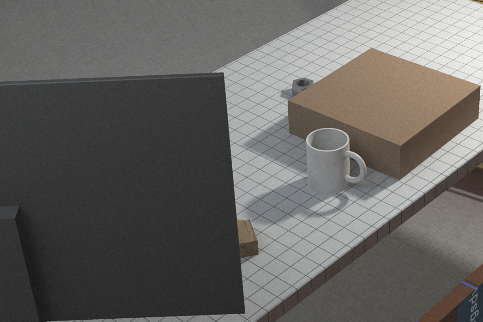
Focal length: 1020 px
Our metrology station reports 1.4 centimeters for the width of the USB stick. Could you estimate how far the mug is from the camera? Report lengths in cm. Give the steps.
True size ≈ 9.0 cm
Edge pixels: (307, 162), (362, 159)
Apparent size = √((362 - 307)² + (162 - 159)²) = 55 px
Distance from the camera = focal length · true size / apparent size = 1020 · 9.0 / 55 = 166.9 cm
